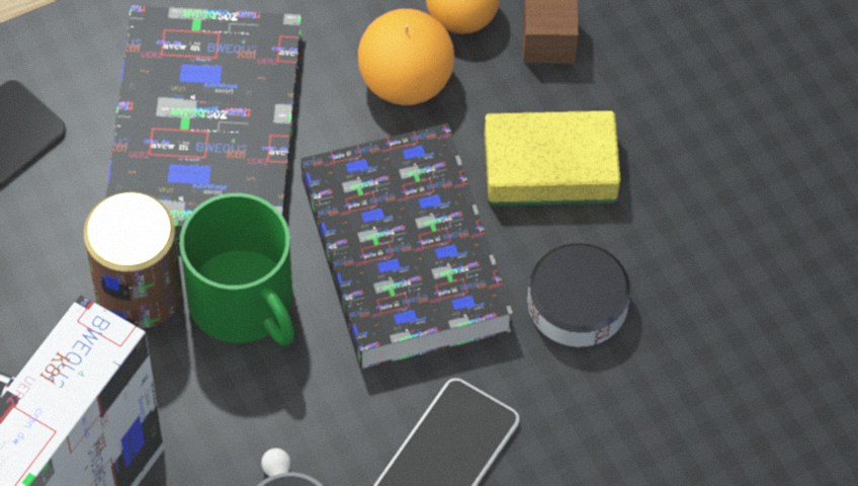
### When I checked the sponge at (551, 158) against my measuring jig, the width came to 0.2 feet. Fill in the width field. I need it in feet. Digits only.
0.2

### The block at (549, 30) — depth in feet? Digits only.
6

